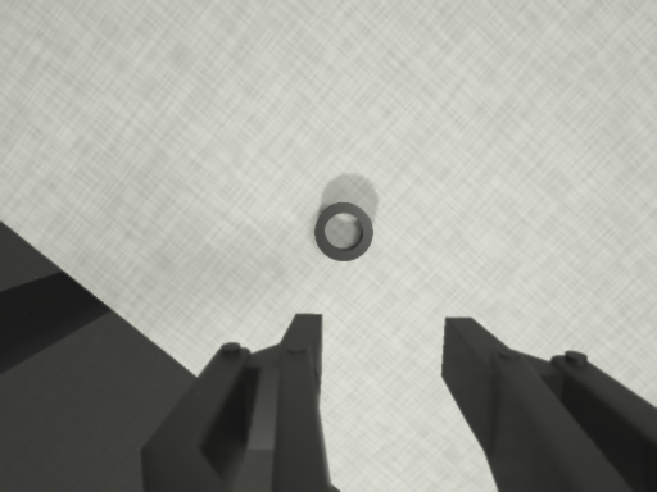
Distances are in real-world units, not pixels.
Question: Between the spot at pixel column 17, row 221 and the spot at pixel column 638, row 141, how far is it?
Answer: 536 millimeters

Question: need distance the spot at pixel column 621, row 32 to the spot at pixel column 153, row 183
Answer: 405 millimeters

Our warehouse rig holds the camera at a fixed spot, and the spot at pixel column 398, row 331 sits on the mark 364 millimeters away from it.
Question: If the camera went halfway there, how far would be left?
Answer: 182 millimeters

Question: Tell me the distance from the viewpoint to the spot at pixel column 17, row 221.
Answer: 352 millimeters

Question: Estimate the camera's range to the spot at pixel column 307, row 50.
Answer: 328 millimeters

